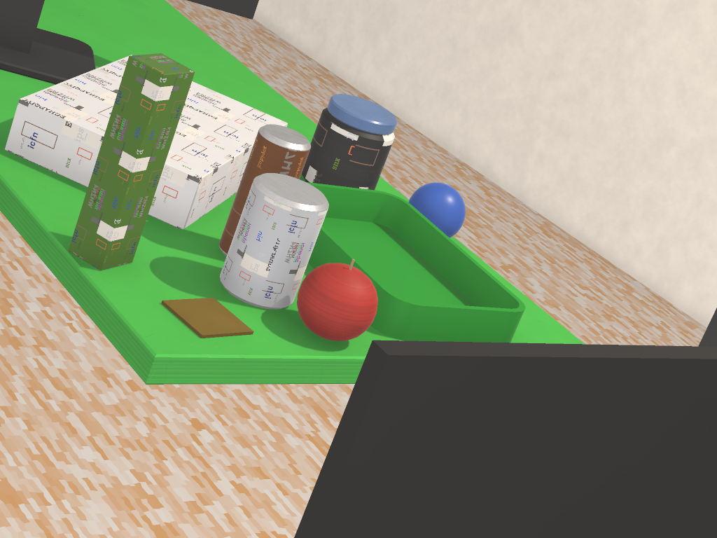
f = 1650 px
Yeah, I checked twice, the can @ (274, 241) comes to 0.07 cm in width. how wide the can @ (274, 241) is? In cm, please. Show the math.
0.07 cm can't be right, so I'll go by the picture.
Depth ≈ 152.7 cm
Endpoints: (237, 228), (310, 255)
Size in pixels = sqrt((310 - 237)^2 + (255 - 228)^2) = 78 px
Physical size = depth * size in pixels / focal length = 152.7 * 78 / 1650 = 7.2 cm
